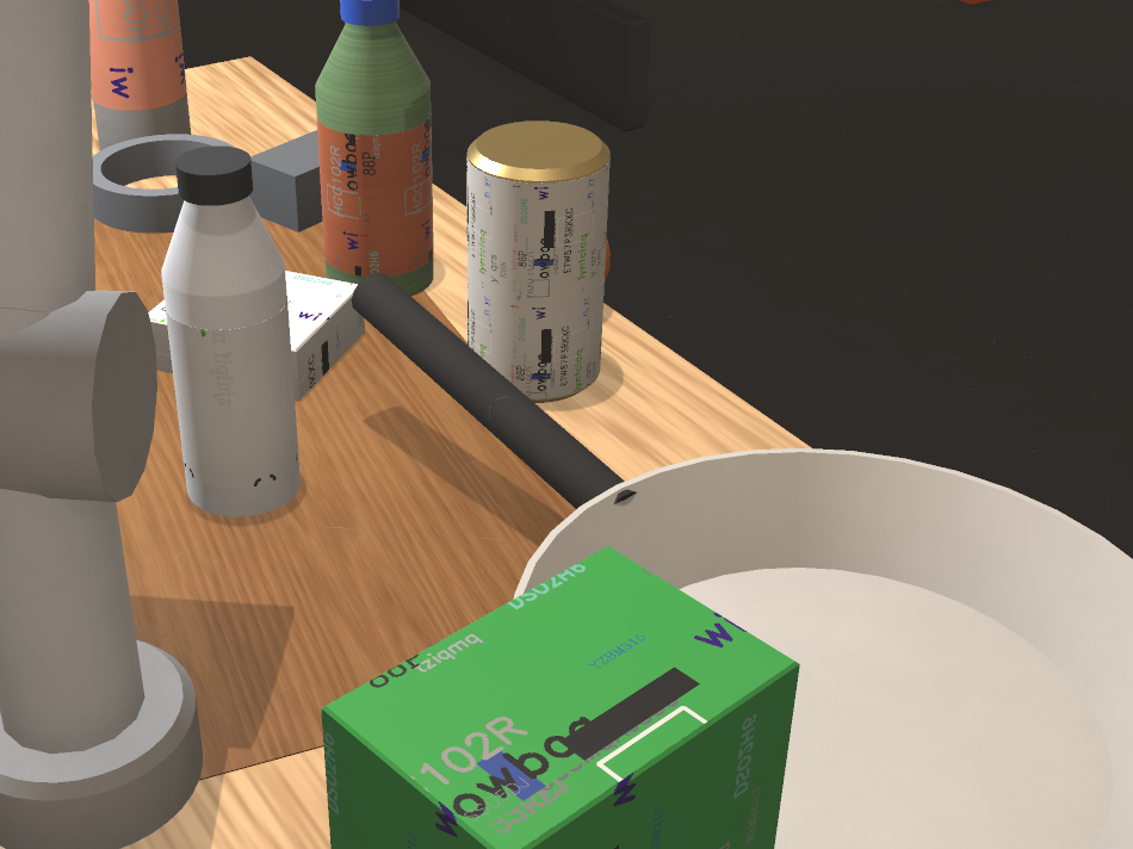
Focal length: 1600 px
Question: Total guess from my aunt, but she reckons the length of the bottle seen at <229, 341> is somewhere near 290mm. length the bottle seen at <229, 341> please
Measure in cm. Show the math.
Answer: Distance from the camera ≈ 67.0 cm
Edges: (209, 147), (250, 515)
Span in the image = √((250 - 209)² + (515 - 147)²) = 370 px
Actual span = distance from the camera · span in the image / focal length = 67.0 · 370 / 1600 = 15.5 cm
